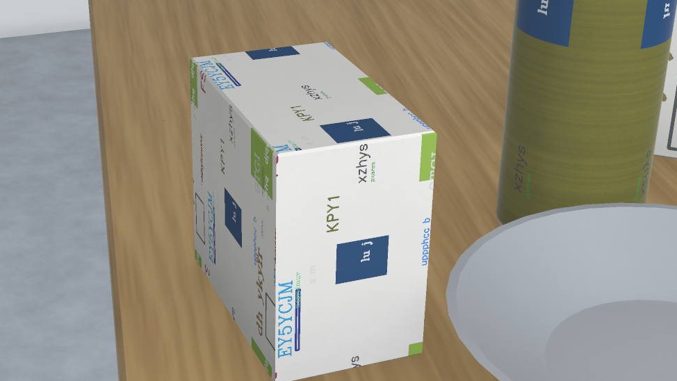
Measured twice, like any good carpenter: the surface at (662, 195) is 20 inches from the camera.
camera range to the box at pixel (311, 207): 14.1 inches
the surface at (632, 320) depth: 16.3 inches
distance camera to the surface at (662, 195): 20 inches
